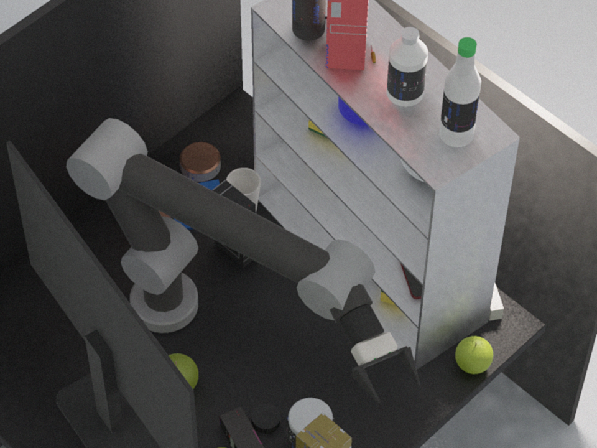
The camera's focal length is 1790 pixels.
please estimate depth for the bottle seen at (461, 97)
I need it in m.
about 2.96 metres

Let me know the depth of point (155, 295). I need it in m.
about 3.47 metres

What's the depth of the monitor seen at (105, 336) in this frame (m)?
about 3.18 metres

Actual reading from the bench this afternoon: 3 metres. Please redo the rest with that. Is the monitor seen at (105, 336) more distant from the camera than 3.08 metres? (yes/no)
no

